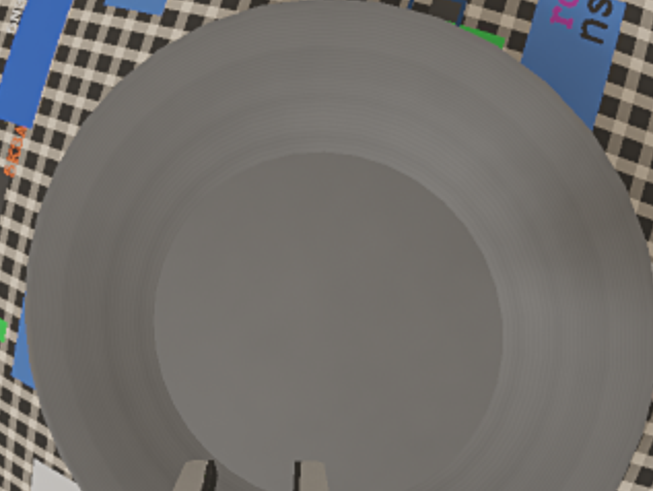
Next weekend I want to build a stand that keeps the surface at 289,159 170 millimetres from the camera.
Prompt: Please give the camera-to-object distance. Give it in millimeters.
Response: 201 millimetres

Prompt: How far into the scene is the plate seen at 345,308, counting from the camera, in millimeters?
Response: 199 millimetres

